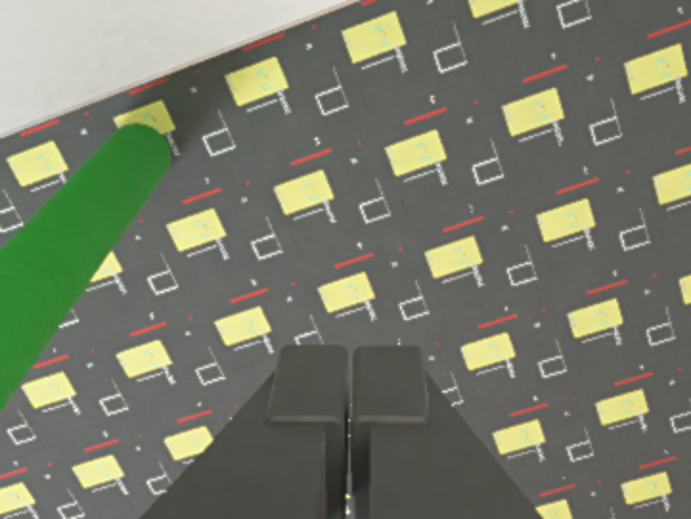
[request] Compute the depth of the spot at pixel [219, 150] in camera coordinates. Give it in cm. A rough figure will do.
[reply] About 128 cm
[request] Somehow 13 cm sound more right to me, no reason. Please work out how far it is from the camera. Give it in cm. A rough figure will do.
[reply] About 128 cm
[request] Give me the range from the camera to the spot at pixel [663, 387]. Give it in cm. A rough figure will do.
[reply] About 141 cm
